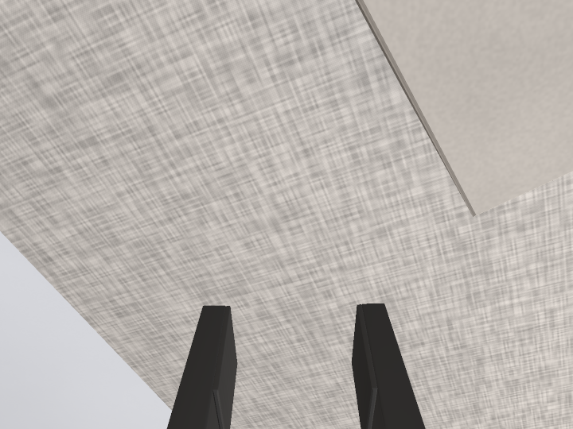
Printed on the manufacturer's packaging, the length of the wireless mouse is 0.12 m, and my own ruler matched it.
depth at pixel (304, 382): 0.215 m.
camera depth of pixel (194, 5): 0.119 m.
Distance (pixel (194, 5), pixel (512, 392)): 0.218 m.
